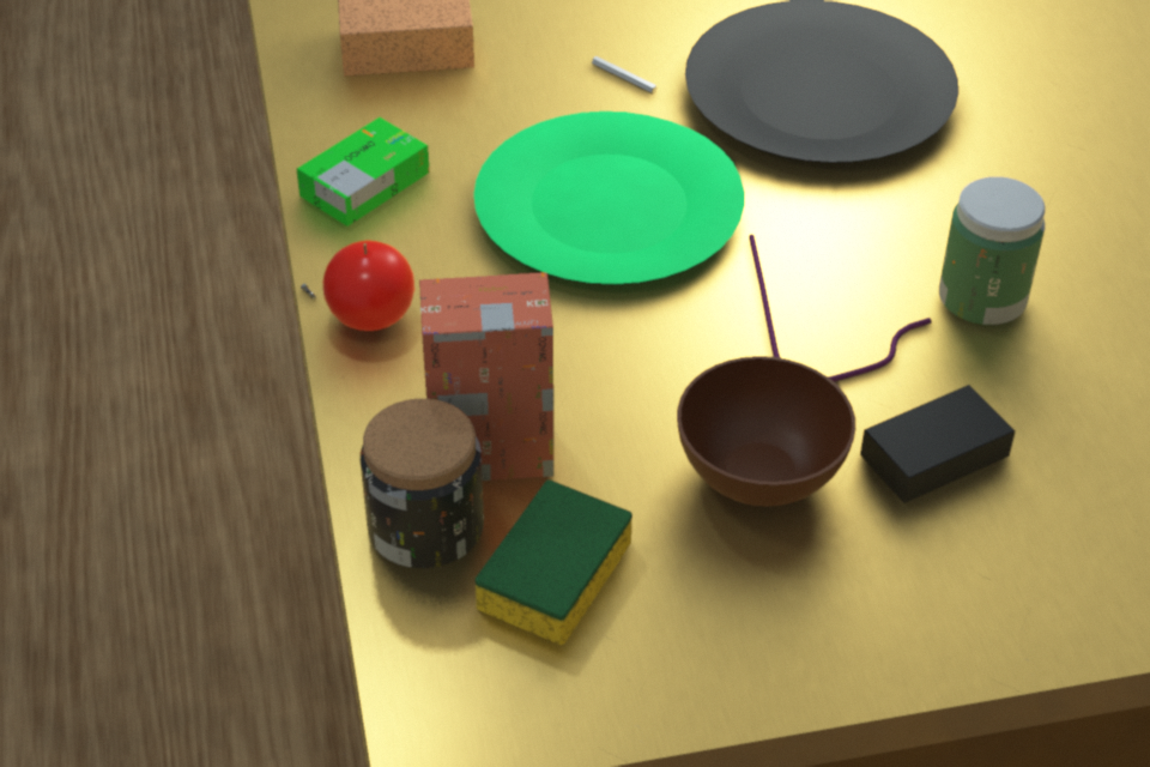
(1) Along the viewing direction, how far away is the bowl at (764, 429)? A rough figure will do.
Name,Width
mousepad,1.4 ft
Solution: 5 ft
